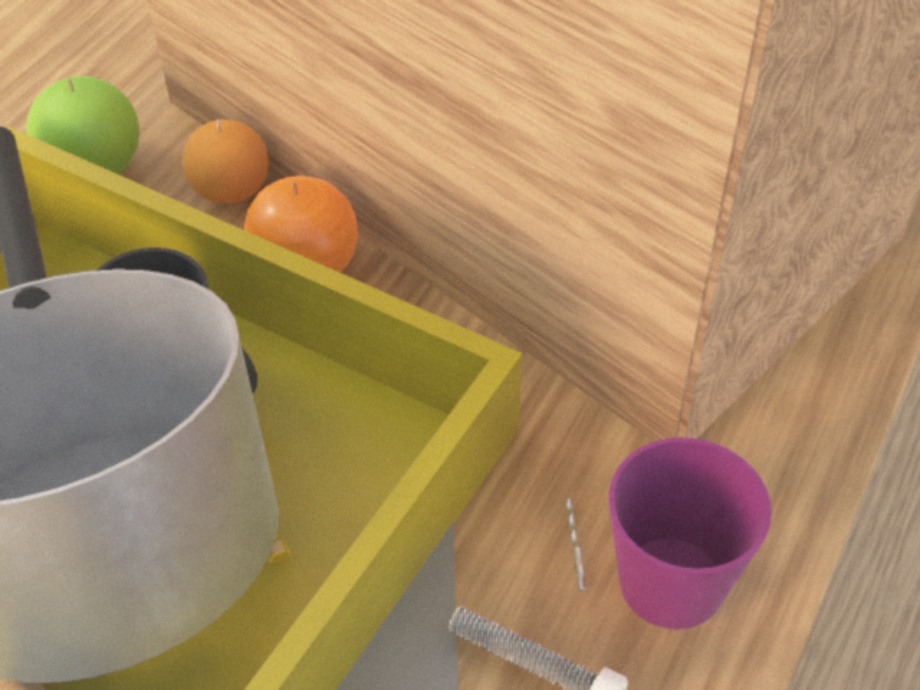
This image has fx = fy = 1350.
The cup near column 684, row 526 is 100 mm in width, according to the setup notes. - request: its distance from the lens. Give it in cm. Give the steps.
Physical span = 10.0 cm, as given
Edge pixels: (612, 484), (742, 571)
Apparent span = √((742 - 612)² + (571 - 484)²) = 156 px
Depth = focal length × physical span / apparent span = 1350 × 10.0 / 156 = 86.5 cm
